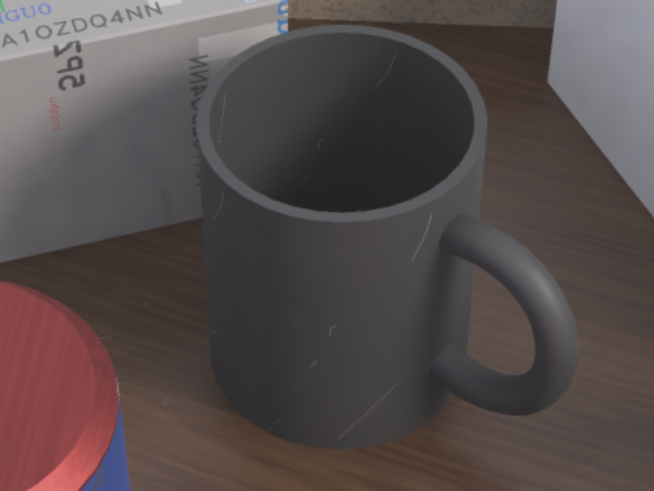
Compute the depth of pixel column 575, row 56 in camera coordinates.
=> 0.573 meters from the camera.
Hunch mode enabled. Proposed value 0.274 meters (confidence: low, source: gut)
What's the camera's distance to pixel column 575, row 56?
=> 0.573 meters, roughly.
